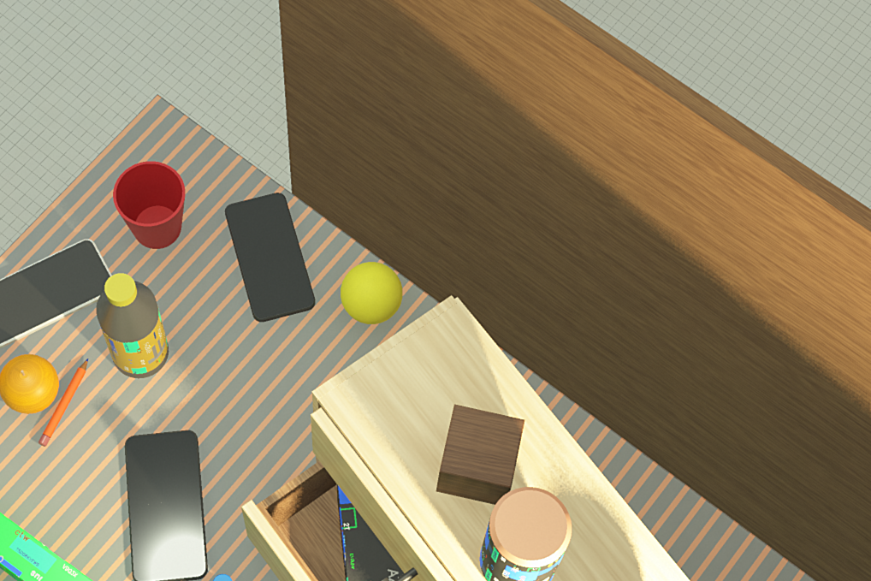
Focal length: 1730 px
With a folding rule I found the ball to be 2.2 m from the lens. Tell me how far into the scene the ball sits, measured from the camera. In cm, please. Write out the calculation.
Distance ≈ 220.0 cm (given)
So the depth is 220.0 cm.
